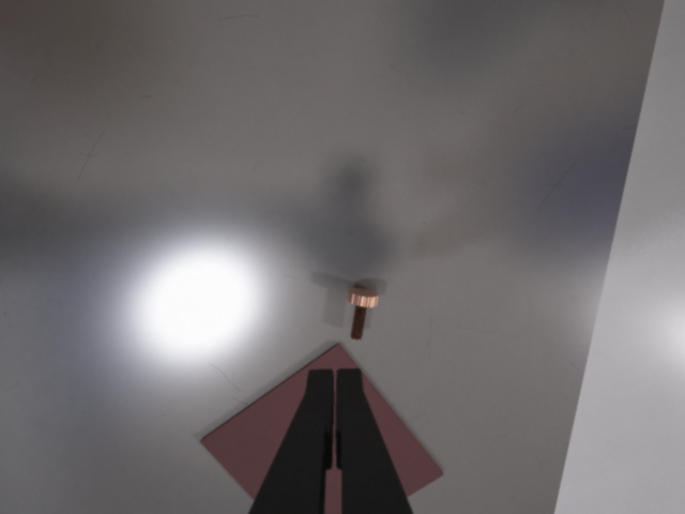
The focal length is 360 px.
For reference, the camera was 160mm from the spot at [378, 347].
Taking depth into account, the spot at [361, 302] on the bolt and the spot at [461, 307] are 45mm apart.
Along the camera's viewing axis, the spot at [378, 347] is 160mm out.
